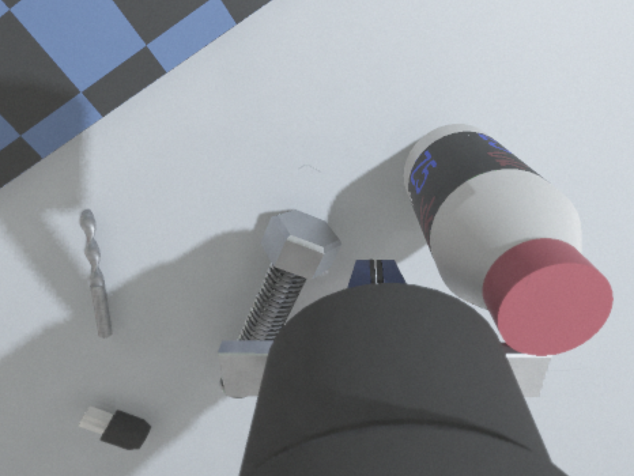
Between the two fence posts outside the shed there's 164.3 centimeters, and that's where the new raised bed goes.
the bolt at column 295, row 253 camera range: 19 centimeters
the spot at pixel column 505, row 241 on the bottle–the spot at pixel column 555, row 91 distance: 11 centimeters
